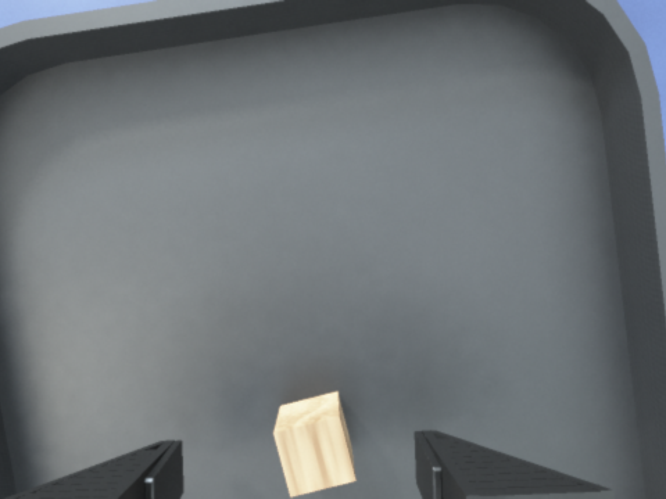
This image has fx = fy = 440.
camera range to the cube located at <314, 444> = 0.138m
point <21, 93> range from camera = 0.152m
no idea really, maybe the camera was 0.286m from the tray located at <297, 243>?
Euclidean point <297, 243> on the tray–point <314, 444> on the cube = 0.066m
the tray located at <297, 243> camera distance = 0.156m
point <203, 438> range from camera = 0.159m
